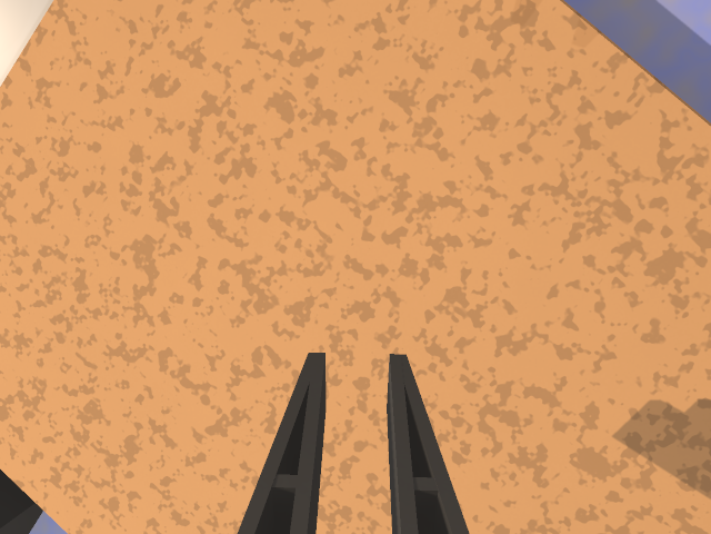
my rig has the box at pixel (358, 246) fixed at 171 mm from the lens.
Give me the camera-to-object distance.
171 mm.
